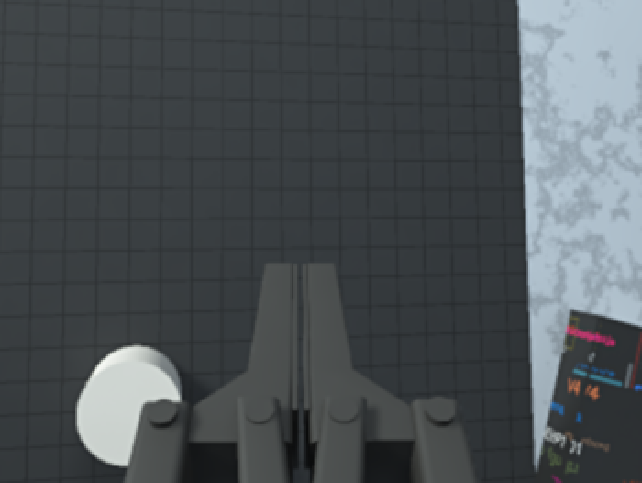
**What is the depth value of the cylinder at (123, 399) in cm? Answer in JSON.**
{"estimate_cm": 24.5}

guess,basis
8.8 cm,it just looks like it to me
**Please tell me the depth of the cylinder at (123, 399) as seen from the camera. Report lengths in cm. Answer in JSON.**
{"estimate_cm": 24.5}

